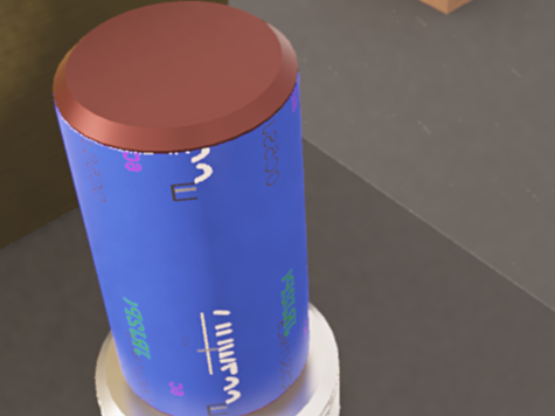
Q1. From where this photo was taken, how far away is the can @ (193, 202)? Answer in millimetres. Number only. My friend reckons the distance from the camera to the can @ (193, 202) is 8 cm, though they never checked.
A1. 266

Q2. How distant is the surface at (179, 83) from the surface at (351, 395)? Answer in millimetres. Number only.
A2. 164

